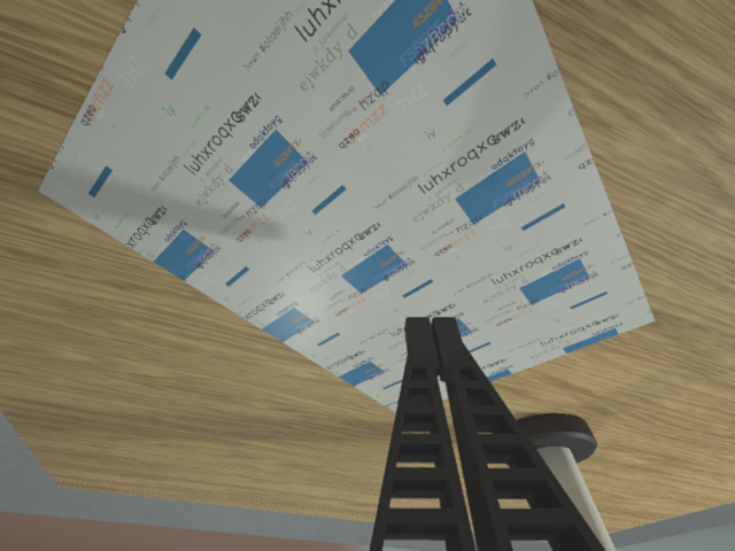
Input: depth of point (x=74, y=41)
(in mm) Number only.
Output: 114
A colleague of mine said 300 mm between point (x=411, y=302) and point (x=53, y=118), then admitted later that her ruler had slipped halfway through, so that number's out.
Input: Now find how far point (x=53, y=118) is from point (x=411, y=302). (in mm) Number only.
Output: 193
